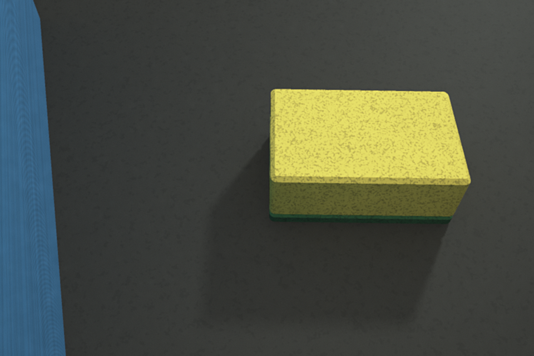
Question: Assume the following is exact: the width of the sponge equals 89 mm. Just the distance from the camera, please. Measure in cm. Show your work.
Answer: Actual size ≈ 8.9 cm, as given
Edge pixels: (269, 155), (464, 158)
Size in the image = √((464 - 269)² + (158 - 155)²) = 195 px
Focal length ≈ 560 px
Depth = focal length × actual size / size in the image = 560 × 8.9 / 195 = 25.6 cm
